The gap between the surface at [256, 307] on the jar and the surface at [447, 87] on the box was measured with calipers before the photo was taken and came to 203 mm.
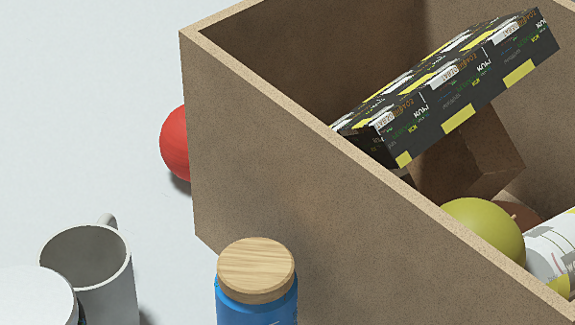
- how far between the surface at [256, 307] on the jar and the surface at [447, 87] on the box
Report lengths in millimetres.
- 203 mm.
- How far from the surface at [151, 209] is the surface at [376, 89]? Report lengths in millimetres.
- 229 mm.
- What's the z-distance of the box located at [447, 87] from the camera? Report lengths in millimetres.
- 794 mm.
